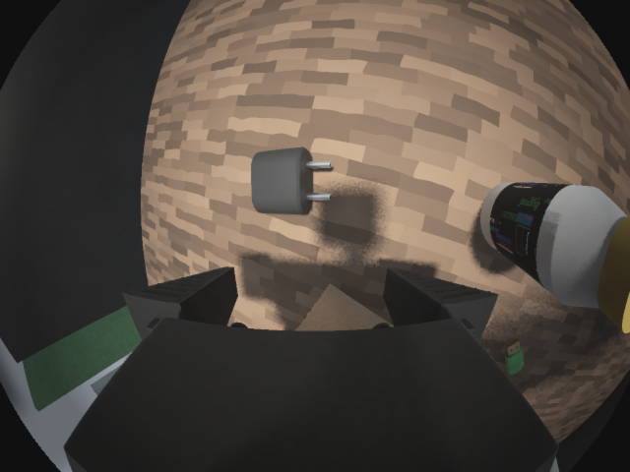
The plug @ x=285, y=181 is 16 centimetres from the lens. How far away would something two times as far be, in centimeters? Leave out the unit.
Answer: 32
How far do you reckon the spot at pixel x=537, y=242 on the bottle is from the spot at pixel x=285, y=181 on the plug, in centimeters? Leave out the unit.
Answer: 16.7
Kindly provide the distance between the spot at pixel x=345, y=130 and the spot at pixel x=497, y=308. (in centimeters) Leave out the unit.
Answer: 22.1
